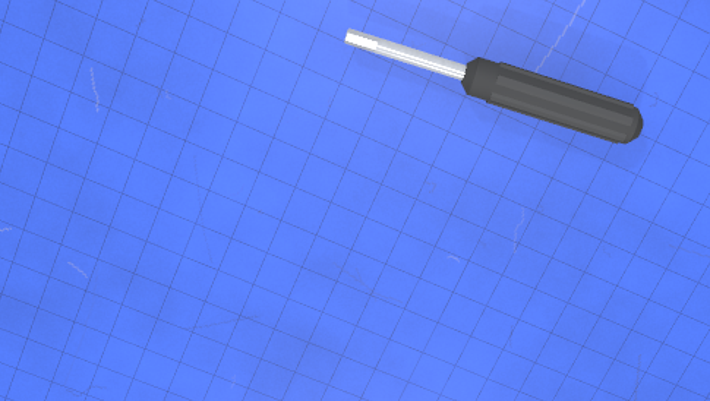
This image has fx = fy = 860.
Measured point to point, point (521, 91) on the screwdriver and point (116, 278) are 6 in apart.
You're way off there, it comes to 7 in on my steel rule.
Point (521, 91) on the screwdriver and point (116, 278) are 7 in apart.
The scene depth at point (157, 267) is 14 in.
